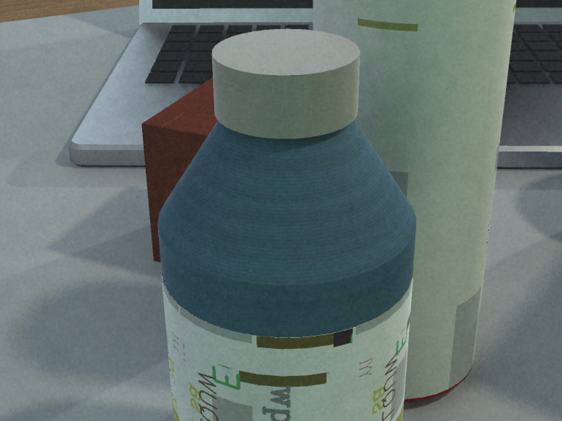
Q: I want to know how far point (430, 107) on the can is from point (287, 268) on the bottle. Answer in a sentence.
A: That's roughly 7.1 cm.
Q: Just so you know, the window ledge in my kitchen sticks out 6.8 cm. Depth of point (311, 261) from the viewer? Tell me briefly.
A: Depth: 16.8 cm.
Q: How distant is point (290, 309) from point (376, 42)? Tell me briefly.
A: Just about 7.6 cm.
